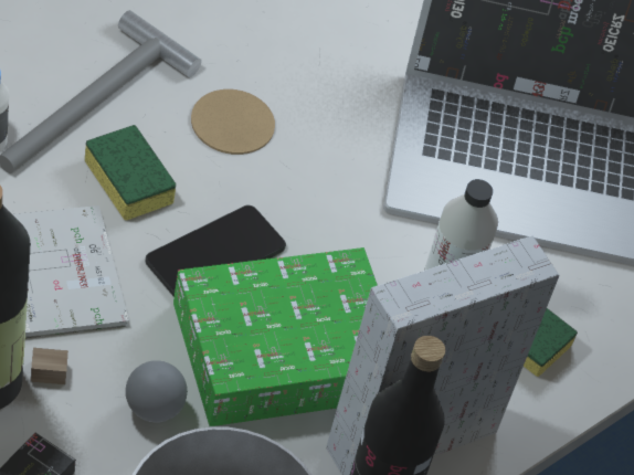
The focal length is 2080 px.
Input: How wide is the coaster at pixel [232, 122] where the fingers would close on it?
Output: 0.1 meters
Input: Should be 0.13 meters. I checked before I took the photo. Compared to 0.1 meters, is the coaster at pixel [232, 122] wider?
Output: Yes
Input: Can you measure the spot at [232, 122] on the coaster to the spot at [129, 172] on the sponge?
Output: 0.23 meters
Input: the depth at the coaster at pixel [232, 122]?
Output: 3.26 meters
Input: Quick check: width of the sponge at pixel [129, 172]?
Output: 0.09 meters
